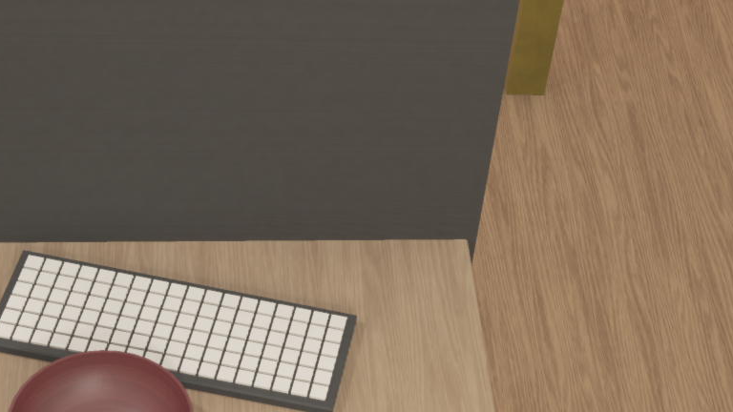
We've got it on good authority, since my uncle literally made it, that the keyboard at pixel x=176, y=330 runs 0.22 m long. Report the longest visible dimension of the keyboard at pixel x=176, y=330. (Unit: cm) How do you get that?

Real size = 22.0 cm (your figure)
No estimate is needed, so the answer is 22.0 cm.
